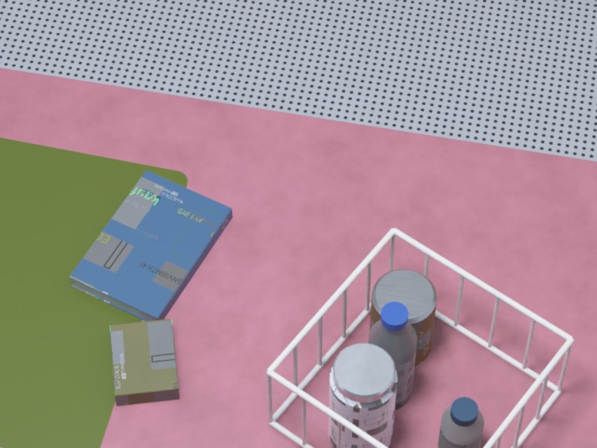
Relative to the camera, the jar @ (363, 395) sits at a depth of 6.1 ft.
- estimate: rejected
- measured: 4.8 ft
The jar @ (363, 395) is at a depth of 4.8 ft.
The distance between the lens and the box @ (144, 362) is 5.2 ft.
